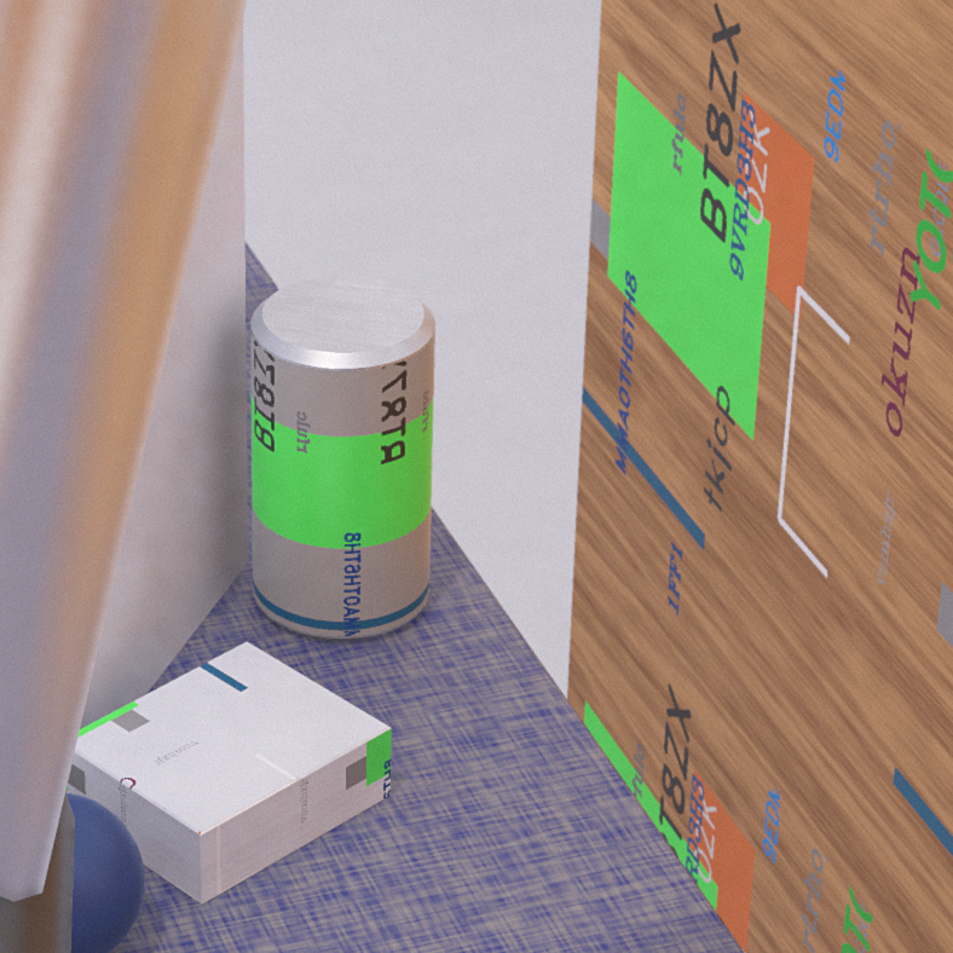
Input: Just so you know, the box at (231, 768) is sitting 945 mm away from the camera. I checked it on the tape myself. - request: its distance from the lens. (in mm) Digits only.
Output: 945
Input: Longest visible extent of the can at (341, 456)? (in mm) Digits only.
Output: 108
